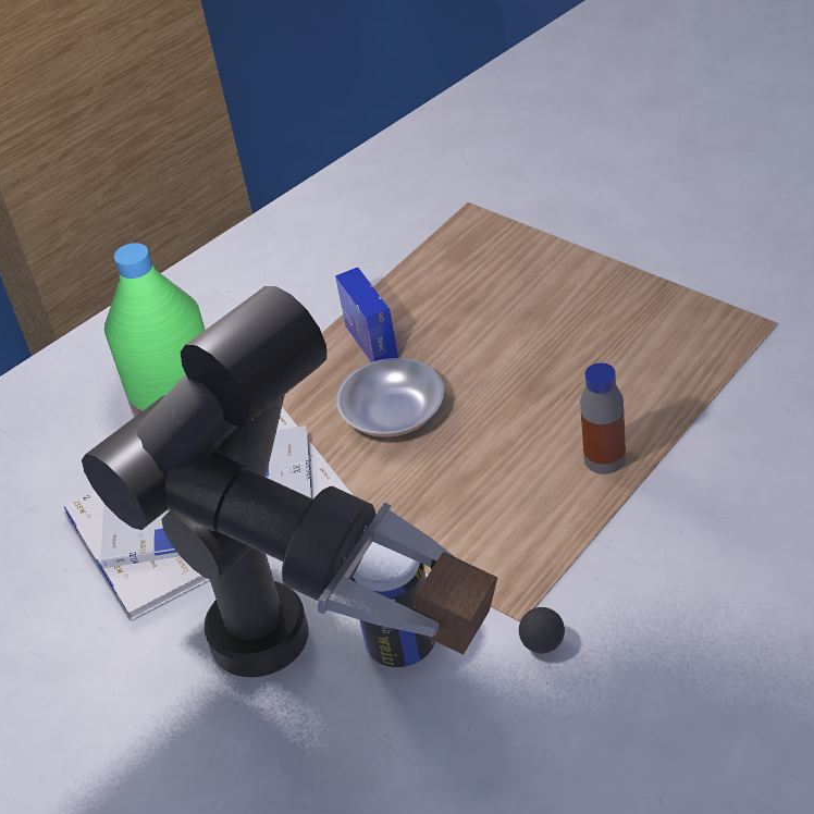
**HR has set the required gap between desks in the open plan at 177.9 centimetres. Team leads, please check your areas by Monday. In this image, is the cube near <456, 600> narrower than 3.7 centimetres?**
No.

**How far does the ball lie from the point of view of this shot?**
147.8 centimetres.

